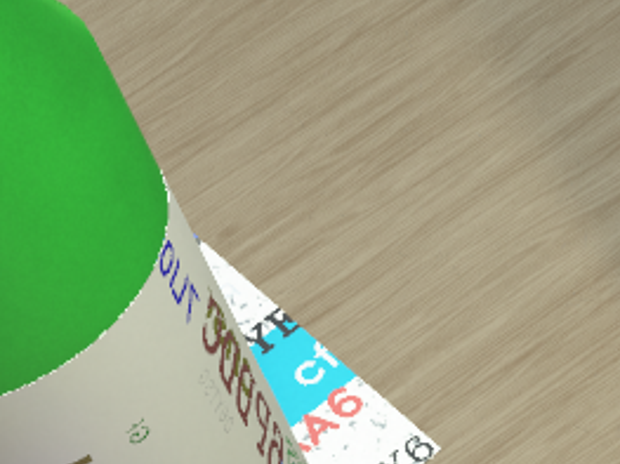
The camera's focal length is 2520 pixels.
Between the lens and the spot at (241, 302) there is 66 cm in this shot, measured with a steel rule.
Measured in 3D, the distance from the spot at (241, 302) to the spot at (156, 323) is 19 cm.
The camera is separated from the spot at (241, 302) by 66 cm.
